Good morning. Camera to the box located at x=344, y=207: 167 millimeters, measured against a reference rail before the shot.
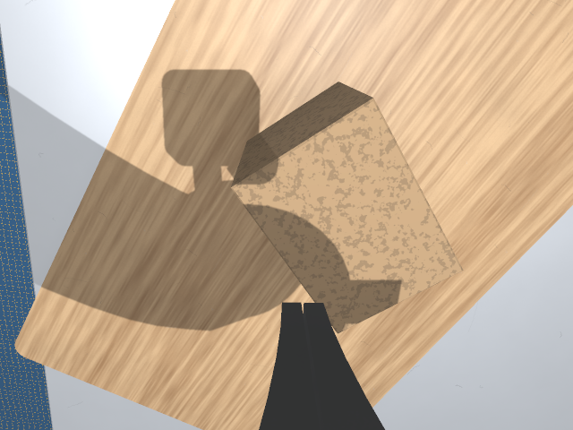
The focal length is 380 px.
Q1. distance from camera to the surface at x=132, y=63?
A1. That's 232 millimeters.

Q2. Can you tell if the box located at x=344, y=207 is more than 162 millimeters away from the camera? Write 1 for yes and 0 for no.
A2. 1

